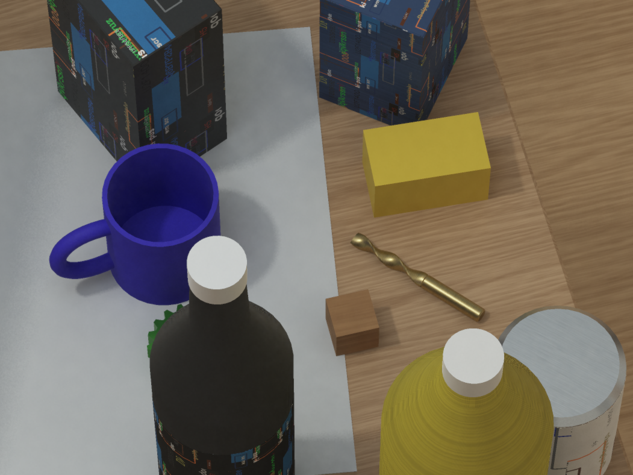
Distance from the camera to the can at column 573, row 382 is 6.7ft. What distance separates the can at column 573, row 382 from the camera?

6.7ft

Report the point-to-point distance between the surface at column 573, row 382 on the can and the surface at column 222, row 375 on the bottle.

About 0.7ft

